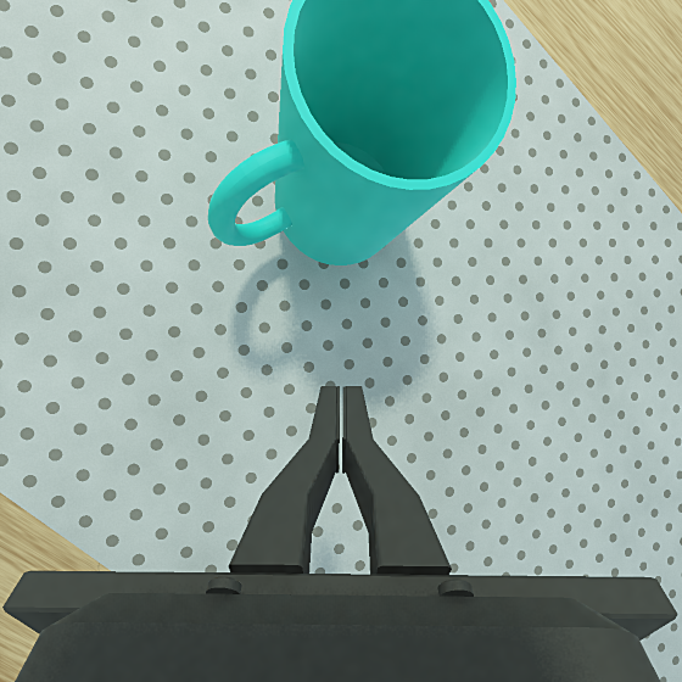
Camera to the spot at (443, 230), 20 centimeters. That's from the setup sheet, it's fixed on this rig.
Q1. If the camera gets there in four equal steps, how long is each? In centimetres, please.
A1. 5

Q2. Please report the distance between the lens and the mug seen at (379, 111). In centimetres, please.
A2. 15.7

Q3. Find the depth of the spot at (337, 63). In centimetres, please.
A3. 13

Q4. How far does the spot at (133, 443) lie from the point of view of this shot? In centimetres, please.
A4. 16.9

